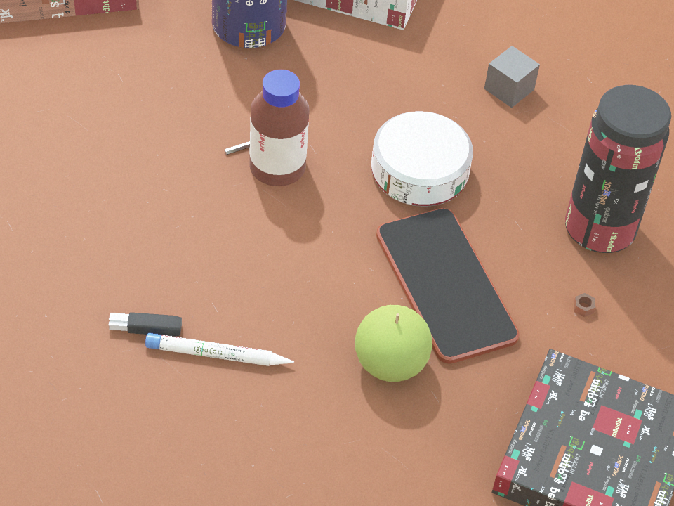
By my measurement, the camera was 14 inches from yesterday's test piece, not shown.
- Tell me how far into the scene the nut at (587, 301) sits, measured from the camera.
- 51.5 inches
